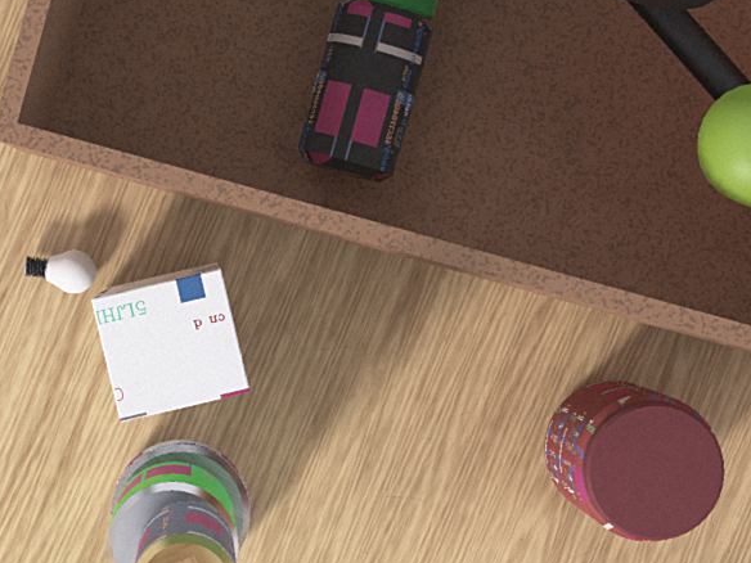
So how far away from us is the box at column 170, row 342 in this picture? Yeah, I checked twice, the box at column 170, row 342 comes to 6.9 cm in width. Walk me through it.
Real size = 6.9 cm (as stated)
Edge pixels: (106, 356), (232, 327)
Apparent size = sqrt((232 - 106)**2 + (356 - 327)**2) = 129 px
Focal length ~ 2160 px
Depth = focal length * real size / apparent size = 2160 * 6.9 / 129 = 115.5 cm
